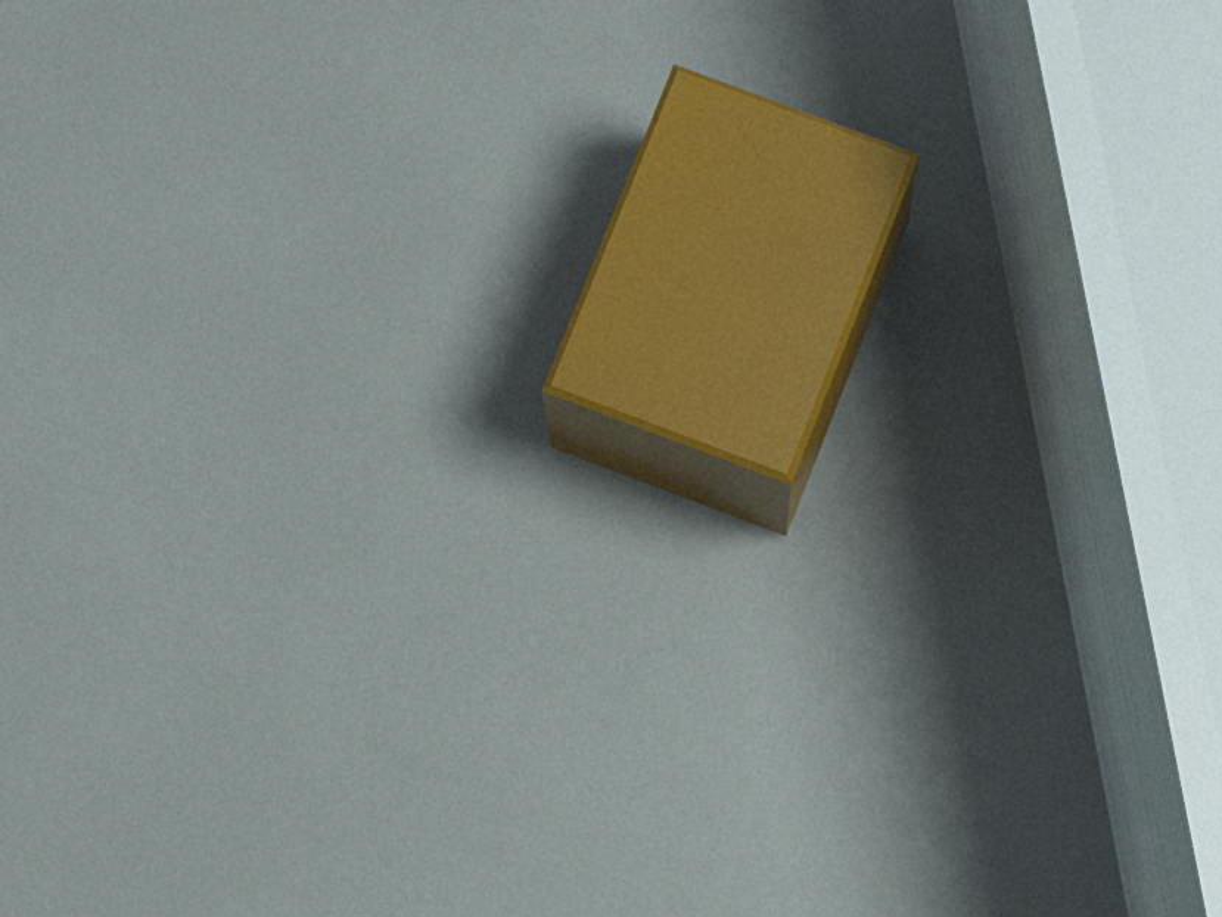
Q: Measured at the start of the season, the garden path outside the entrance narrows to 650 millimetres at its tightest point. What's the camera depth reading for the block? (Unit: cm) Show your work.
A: Actual size ≈ 3.6 cm
Edge pixels: (600, 248), (858, 349)
Apparent size = √((858 - 600)² + (349 - 248)²) = 277 px
Focal length ≈ 4280 px
Distance = focal length · actual size / apparent size = 4280 · 3.6 / 277 = 55.6 cm
